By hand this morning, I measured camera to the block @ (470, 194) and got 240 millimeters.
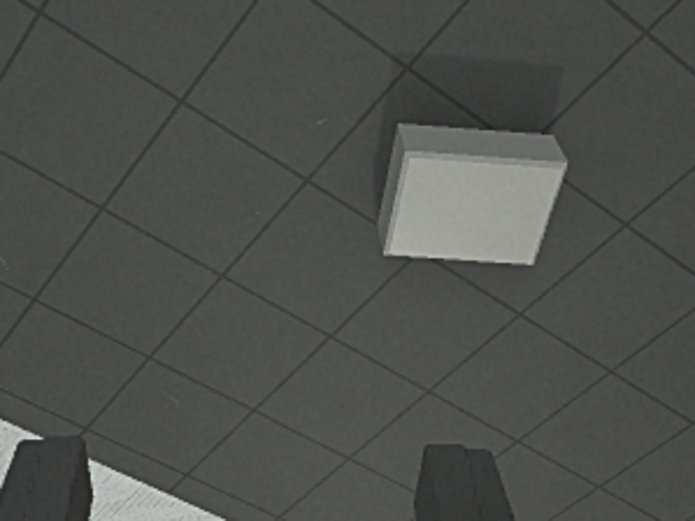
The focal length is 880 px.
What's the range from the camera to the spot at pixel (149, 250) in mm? about 263 millimeters
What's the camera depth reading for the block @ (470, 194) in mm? 240 millimeters
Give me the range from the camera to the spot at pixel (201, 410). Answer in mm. about 307 millimeters
